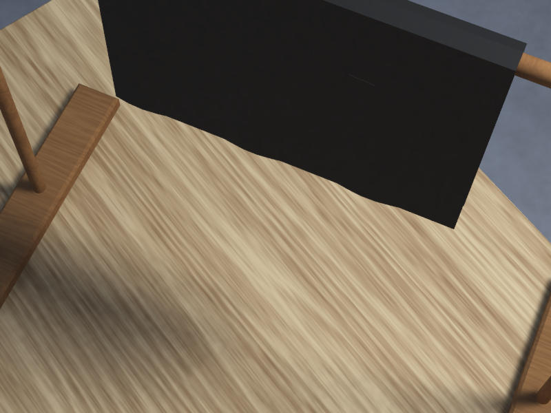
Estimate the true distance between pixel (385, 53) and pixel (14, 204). 36 cm
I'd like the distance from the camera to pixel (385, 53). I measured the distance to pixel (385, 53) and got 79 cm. 79 cm
